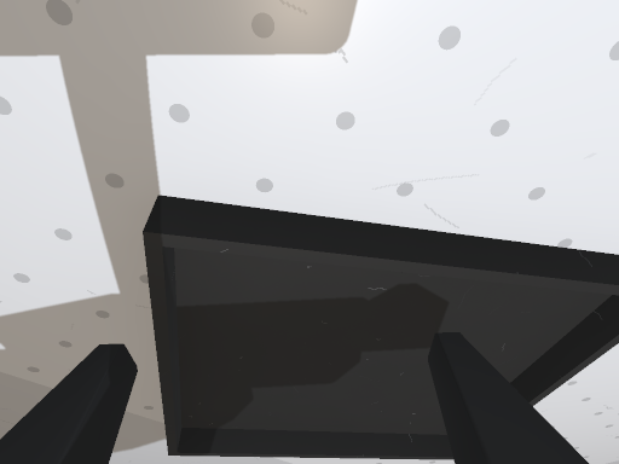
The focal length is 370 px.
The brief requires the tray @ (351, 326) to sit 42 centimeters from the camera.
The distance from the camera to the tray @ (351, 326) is 15 centimeters.
